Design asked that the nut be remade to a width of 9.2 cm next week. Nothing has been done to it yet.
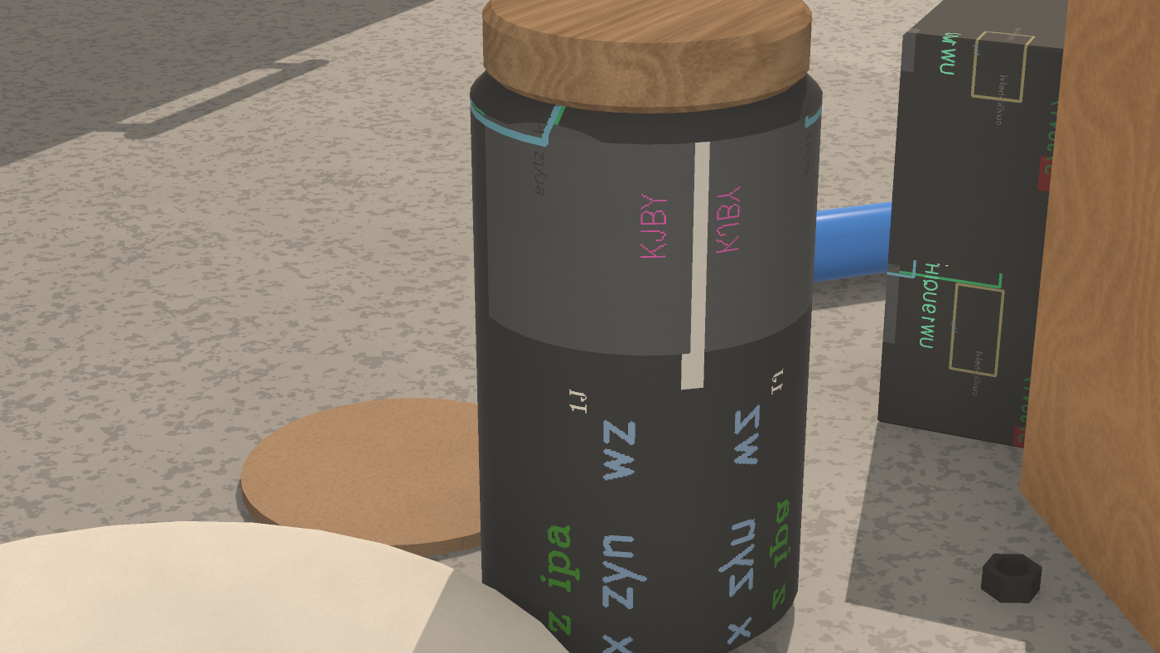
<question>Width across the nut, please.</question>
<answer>1.4 cm</answer>
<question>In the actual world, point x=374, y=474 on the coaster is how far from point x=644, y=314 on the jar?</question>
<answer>14.9 cm</answer>
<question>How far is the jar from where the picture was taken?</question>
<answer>41.3 cm</answer>
